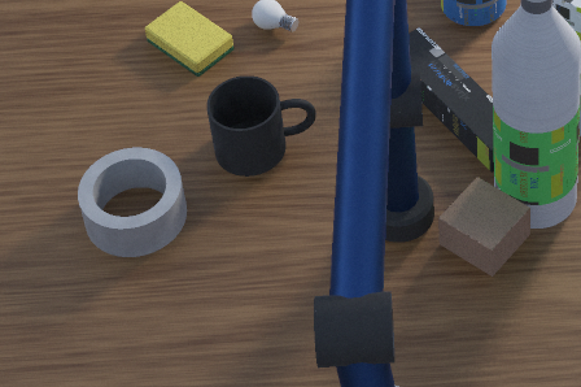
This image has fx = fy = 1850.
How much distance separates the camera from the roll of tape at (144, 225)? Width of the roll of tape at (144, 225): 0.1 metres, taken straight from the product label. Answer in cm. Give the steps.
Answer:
Actual size ≈ 10.0 cm (given)
Edges: (82, 212), (183, 192)
Size in pixels = √((183 − 82)² + (212 − 192)²) = 103 px
Depth = focal length × actual size ÷ size in pixels = 1850 × 10.0 ÷ 103 = 179.6 cm
